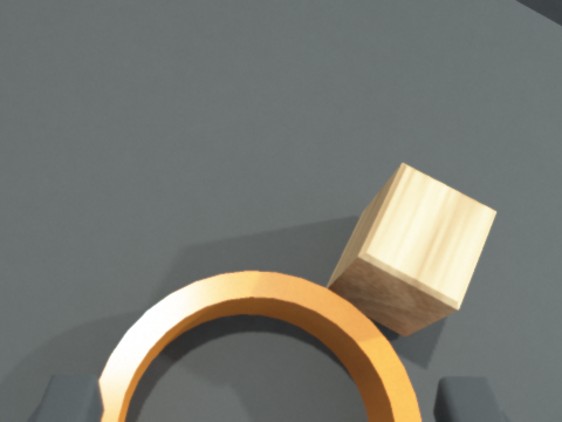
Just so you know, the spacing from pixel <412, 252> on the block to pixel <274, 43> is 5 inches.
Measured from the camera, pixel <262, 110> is 11 inches away.
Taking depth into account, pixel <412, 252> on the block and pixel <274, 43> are 5 inches apart.
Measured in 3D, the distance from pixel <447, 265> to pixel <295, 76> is 5 inches.
